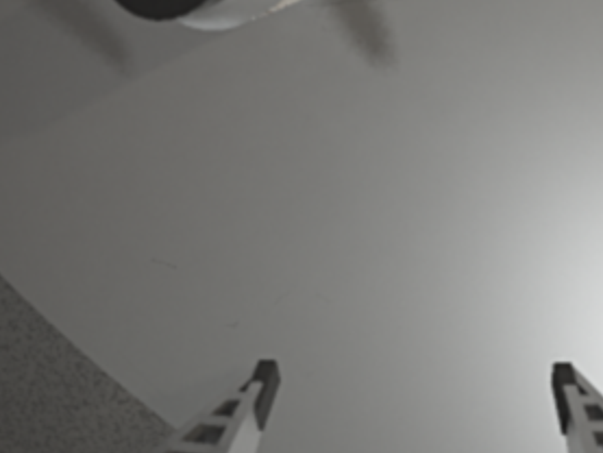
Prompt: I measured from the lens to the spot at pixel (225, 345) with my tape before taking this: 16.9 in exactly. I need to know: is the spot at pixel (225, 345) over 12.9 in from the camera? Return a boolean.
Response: true

